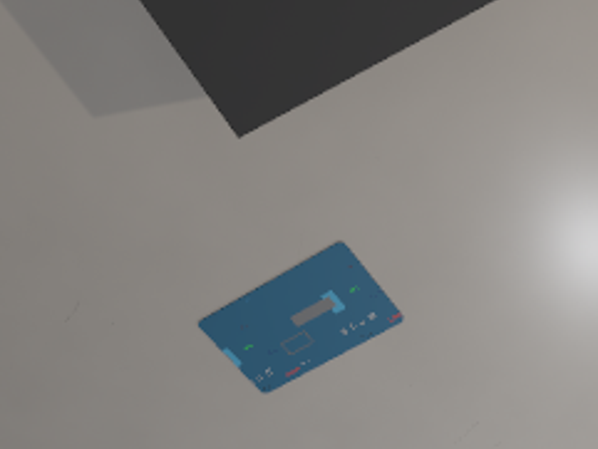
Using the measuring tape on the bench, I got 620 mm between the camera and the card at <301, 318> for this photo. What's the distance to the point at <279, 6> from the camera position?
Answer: approximately 451 mm
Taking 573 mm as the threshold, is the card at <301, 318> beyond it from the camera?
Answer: yes
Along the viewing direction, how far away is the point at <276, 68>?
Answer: approximately 466 mm
